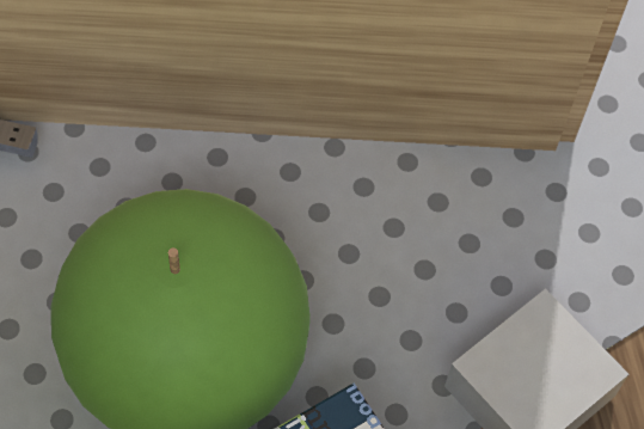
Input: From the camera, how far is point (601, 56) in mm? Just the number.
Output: 432
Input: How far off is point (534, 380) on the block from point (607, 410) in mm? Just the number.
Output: 31
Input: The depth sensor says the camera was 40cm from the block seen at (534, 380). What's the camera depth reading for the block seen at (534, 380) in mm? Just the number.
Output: 400
